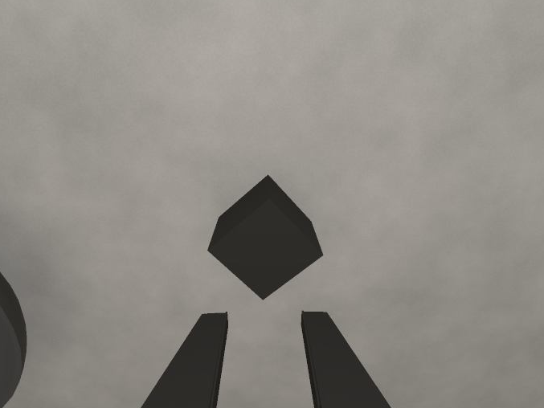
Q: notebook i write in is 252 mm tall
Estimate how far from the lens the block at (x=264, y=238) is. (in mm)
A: 147 mm
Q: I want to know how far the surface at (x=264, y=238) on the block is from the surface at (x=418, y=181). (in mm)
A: 103 mm
